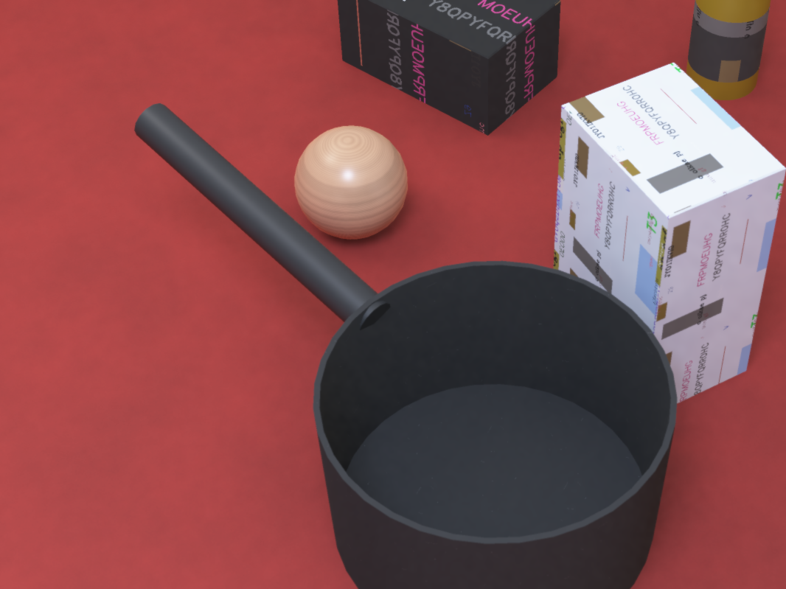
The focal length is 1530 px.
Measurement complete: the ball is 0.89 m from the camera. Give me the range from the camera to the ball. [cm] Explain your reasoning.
Depth = 89.0 cm, as given
So the depth is 89.0 cm.
